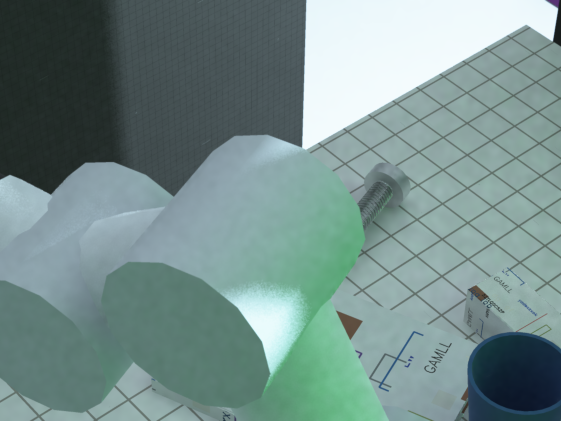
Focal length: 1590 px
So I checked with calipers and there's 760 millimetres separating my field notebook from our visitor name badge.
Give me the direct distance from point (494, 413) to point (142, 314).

About 344 millimetres.

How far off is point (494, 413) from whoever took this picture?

About 1088 millimetres.

